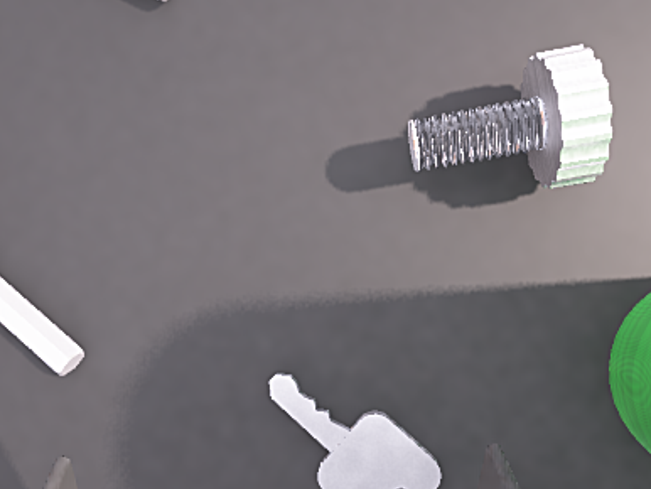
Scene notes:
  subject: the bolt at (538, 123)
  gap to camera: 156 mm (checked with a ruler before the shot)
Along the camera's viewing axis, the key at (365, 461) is 174 mm out.
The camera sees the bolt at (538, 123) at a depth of 156 mm.
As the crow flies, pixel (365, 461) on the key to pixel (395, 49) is 134 mm.
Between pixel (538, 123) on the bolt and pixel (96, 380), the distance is 164 mm.
